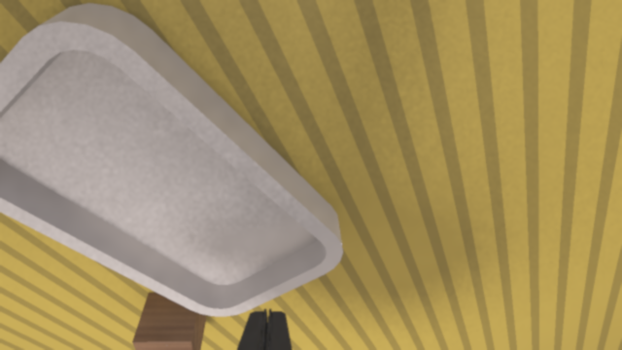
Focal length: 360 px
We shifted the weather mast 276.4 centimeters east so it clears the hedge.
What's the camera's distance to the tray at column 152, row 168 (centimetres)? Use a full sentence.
In camera coordinates, the tray at column 152, row 168 has a depth of 13 centimeters.

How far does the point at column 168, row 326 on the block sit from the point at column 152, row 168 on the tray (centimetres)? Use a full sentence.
The point at column 152, row 168 on the tray and the point at column 168, row 326 on the block are 8.5 centimeters apart.

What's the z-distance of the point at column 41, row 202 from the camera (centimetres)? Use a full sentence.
Relative to the camera, the point at column 41, row 202 sits at a depth of 12.9 centimeters.

